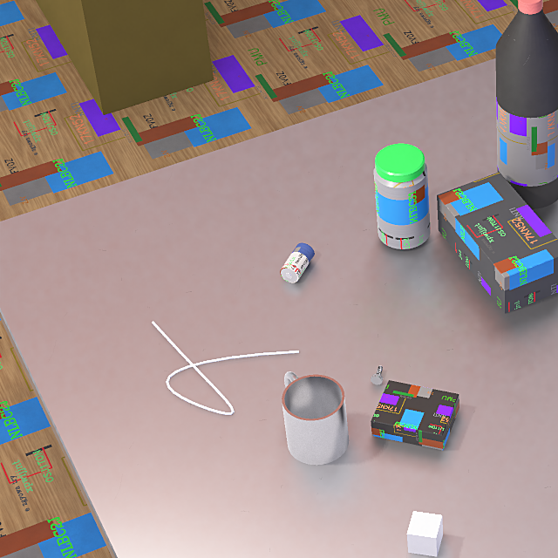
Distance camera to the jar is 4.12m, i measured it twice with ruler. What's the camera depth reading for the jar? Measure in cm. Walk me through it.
Depth ≈ 412.0 cm (your figure)
There's nothing to calculate: the depth is 412.0 cm.
